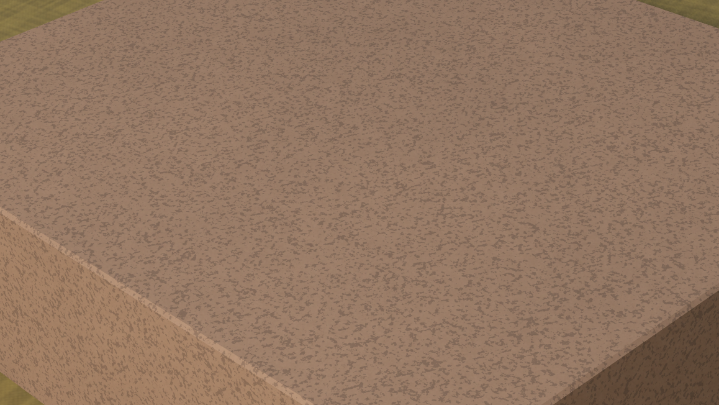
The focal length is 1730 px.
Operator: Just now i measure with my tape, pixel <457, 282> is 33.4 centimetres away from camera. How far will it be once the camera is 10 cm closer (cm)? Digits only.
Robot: 23.4
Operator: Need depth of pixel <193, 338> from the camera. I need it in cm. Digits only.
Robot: 32.5
